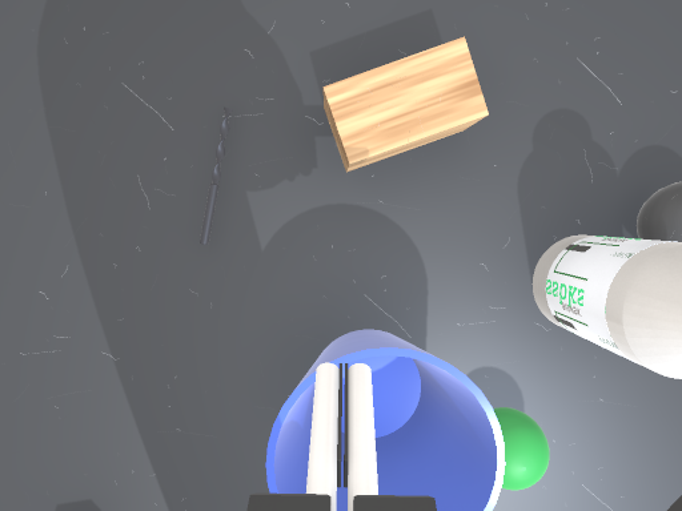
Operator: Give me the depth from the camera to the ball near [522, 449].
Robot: Close to 0.21 m.
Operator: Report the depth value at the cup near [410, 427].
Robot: 0.236 m, roughly.
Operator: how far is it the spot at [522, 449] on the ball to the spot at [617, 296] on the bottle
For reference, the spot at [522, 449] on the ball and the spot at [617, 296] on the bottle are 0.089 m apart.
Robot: You said it's 0.089 m.
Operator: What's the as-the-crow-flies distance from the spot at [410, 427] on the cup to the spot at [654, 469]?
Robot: It comes to 0.147 m.
